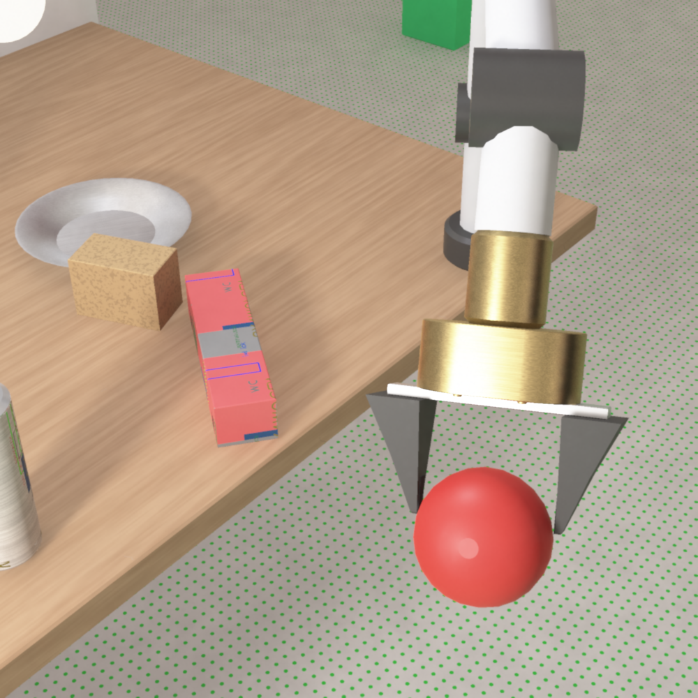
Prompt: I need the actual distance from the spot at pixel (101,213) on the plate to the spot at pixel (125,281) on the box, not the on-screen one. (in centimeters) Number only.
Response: 19.8

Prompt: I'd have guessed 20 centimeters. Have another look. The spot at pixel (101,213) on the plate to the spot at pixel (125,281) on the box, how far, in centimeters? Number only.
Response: 19.8

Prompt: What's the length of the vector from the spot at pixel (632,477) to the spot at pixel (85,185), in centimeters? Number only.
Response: 101

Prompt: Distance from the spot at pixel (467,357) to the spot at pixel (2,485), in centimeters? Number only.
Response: 33.9

